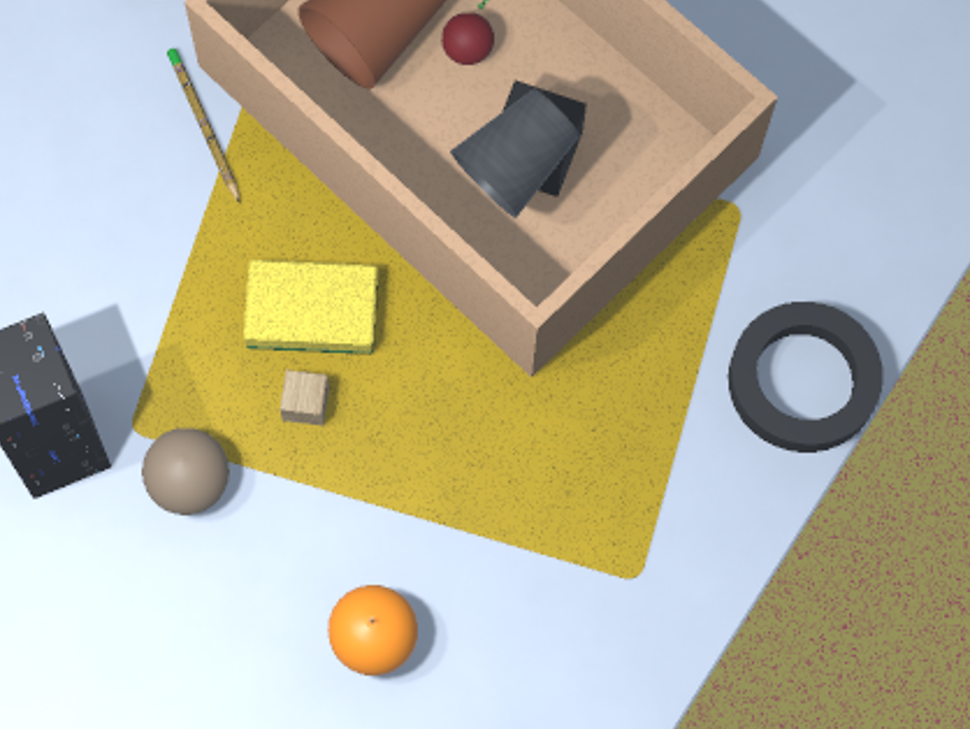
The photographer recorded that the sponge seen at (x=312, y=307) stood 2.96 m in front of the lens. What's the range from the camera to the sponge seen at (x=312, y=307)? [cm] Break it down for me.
Depth = 296.0 cm, as given
There's nothing to calculate: the depth is 296.0 cm.
